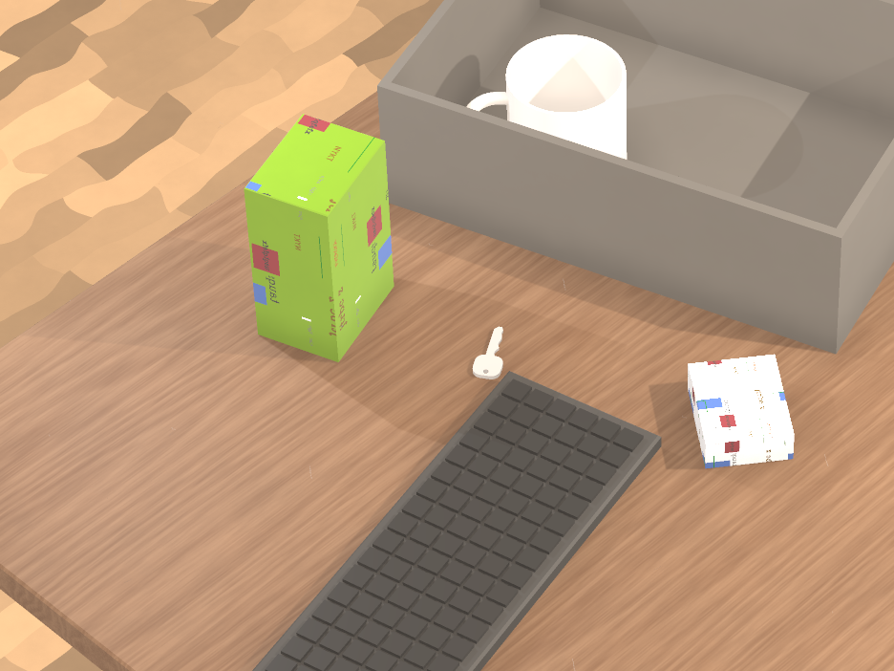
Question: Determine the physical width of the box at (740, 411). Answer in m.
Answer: 0.07 meters

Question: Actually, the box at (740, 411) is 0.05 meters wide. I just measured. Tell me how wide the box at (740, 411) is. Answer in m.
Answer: 0.05 meters

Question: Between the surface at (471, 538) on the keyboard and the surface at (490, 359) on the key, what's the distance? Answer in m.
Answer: 0.14 meters

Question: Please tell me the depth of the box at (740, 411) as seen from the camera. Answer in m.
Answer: 2.15 meters

